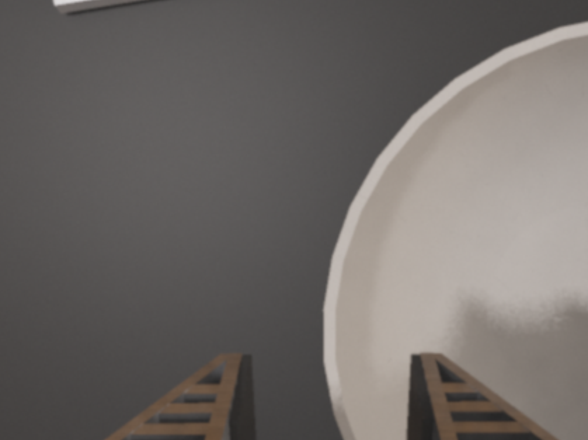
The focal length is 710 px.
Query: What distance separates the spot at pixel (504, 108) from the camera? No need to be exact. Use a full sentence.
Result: The z-distance from the camera to the spot at pixel (504, 108) is 20 cm.
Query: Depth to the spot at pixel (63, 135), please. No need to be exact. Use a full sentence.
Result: Relative to the camera, the spot at pixel (63, 135) sits at a depth of 25 cm.
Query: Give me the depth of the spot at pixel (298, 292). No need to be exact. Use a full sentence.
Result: The spot at pixel (298, 292) has a depth from the camera of 24 cm.
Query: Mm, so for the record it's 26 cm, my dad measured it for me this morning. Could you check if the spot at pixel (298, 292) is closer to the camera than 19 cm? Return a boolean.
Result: False
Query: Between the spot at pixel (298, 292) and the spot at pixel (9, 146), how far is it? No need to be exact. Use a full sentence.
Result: The Euclidean distance from the spot at pixel (9, 146) to the spot at pixel (298, 292) measures 12 cm.
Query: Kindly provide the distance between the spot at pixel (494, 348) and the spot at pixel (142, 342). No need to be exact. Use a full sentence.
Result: As the crow flies, the spot at pixel (494, 348) to the spot at pixel (142, 342) is 13 cm.
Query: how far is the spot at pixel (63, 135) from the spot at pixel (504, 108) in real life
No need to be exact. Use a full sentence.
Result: The vector from the spot at pixel (504, 108) to the spot at pixel (63, 135) has a length of 16 cm.
